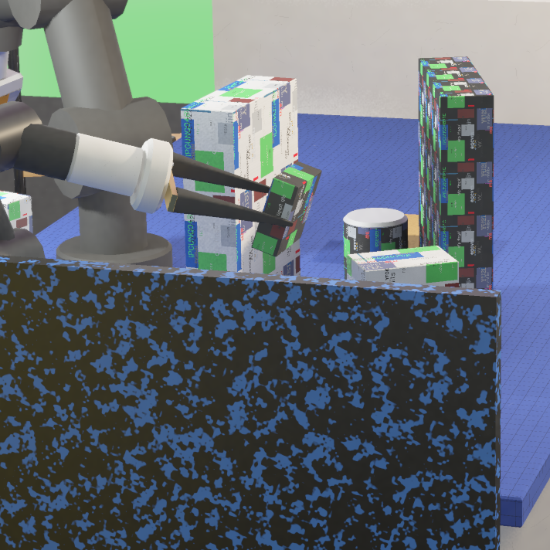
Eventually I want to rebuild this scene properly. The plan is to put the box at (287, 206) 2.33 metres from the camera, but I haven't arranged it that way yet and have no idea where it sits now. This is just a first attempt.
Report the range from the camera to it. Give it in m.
The camera sees the box at (287, 206) at a depth of 2.32 metres.

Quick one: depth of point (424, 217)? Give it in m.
Relative to the camera, point (424, 217) sits at a depth of 2.77 metres.

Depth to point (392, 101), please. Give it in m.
The distance from the camera to point (392, 101) is 3.76 metres.

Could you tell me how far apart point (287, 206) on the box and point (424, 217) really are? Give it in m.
The segment joining point (287, 206) on the box and point (424, 217) has a length of 0.48 metres.

